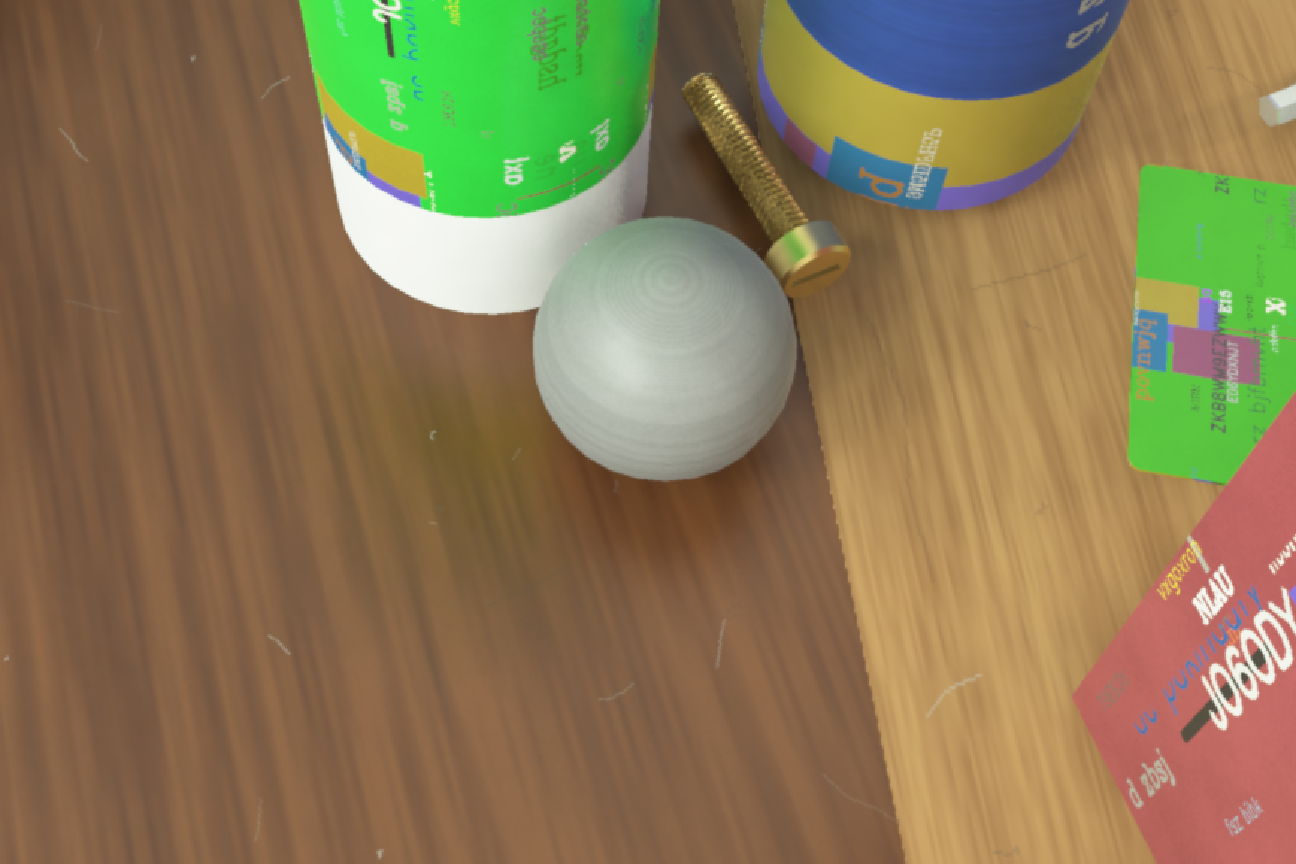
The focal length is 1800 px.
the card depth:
425 mm
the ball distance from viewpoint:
359 mm
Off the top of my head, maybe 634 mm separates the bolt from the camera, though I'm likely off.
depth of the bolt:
420 mm
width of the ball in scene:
55 mm
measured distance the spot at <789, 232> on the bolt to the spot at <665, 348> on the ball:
74 mm
